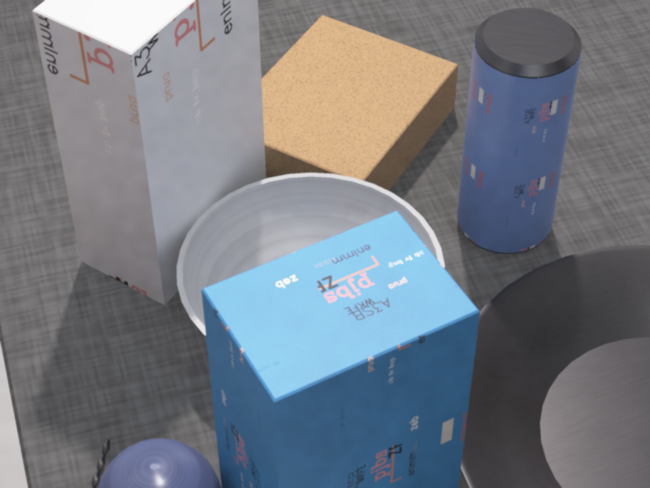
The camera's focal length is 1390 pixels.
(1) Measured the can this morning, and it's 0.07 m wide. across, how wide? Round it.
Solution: 0.07 m wide.
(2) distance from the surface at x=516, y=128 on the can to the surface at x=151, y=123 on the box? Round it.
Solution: 0.24 m
